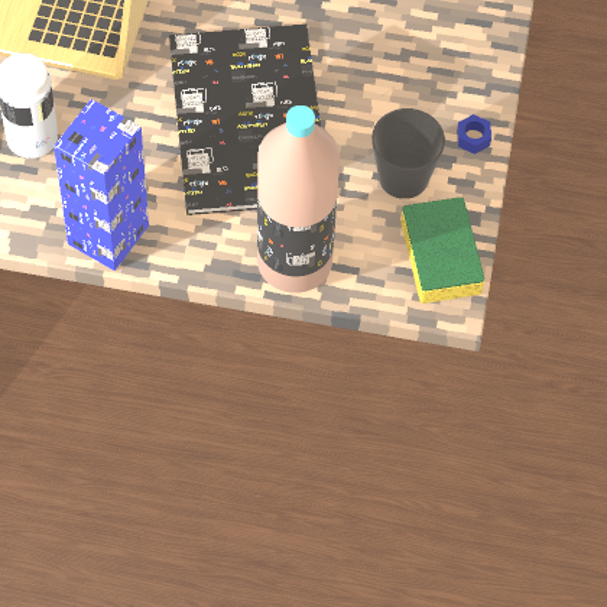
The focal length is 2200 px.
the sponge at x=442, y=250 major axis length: 12 centimetres
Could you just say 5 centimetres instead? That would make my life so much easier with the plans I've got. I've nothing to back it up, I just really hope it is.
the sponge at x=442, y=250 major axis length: 12 centimetres
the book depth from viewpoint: 266 centimetres
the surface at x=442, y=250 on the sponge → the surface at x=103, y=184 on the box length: 41 centimetres
